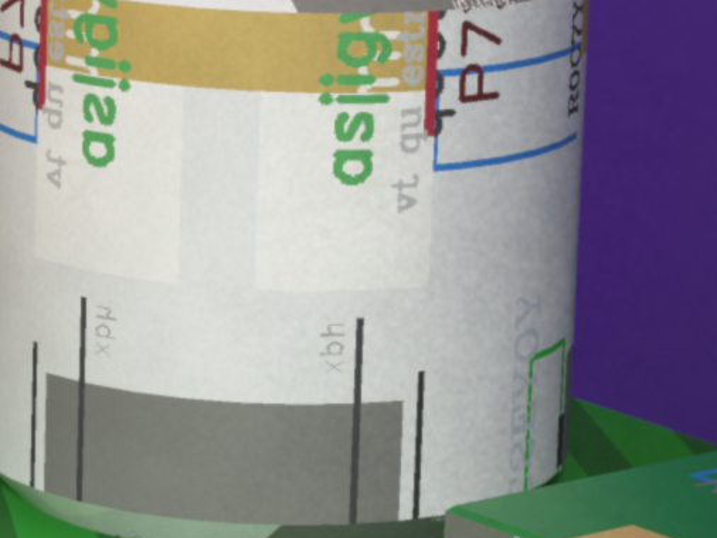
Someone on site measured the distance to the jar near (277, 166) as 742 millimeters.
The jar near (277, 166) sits 742 millimeters from the camera.
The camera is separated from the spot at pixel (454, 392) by 762 millimeters.
